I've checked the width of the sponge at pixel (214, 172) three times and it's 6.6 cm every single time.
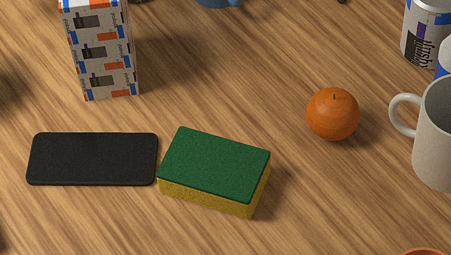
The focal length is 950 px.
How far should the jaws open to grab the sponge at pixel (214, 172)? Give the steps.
True size = 6.6 cm (as stated)
So the width is 6.6 cm.
